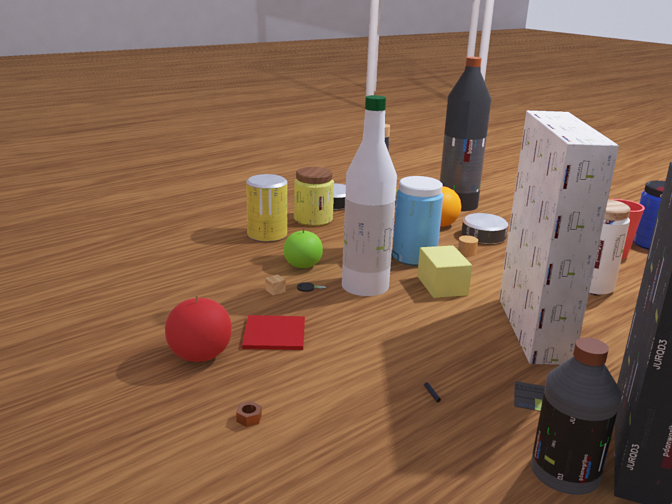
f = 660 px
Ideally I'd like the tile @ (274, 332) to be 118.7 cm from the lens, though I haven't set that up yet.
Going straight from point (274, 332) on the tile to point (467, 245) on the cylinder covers 43.6 cm.
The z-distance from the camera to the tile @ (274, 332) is 91.5 cm.
